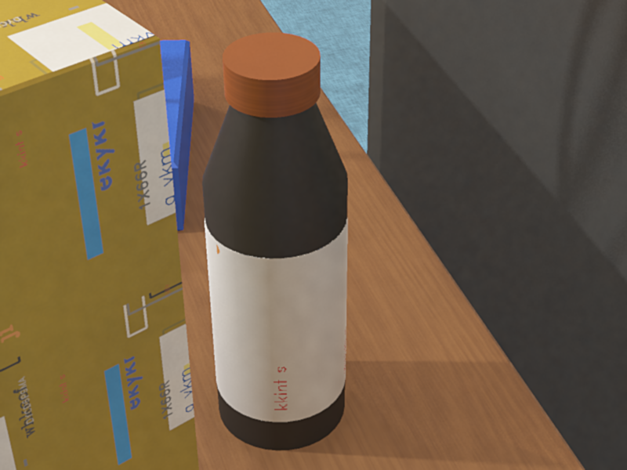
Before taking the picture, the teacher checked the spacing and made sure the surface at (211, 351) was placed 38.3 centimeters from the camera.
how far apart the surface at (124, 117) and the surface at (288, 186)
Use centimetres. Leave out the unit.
9.5

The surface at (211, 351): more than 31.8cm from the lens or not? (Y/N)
Y

